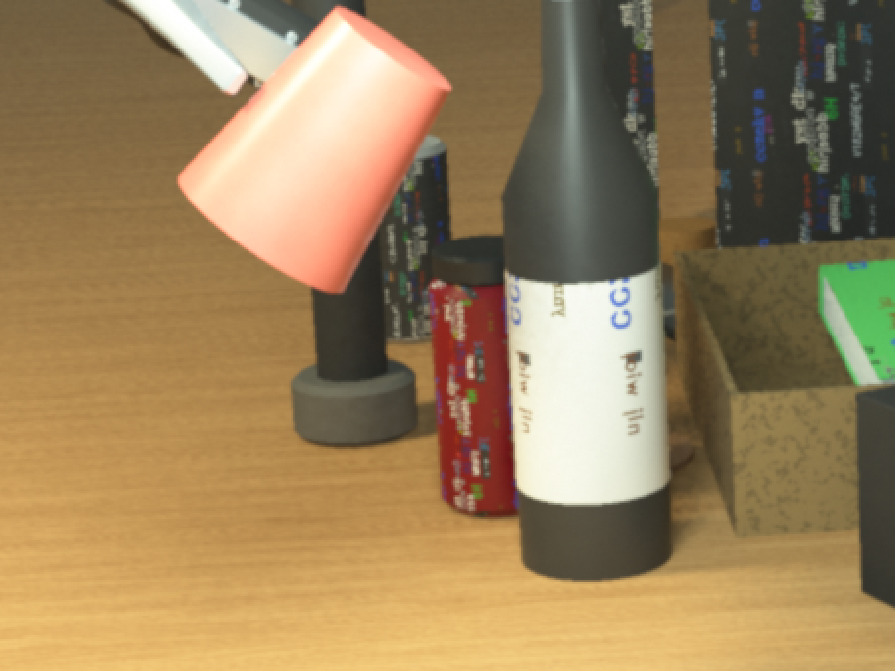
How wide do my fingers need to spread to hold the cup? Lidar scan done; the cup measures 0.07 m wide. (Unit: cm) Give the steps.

Real size = 7.0 cm (given)
No estimate is needed, so the answer is 7.0 cm.
